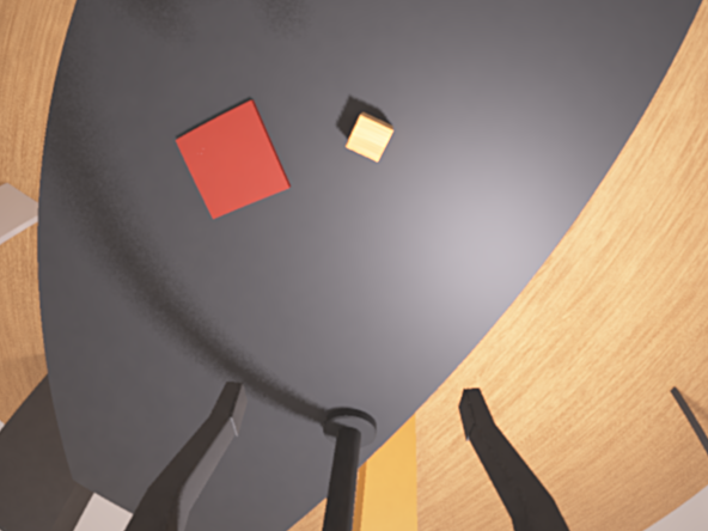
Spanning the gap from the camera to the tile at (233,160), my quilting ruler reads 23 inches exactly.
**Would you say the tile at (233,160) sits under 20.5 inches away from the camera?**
no

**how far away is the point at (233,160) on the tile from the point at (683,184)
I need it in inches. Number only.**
94.4

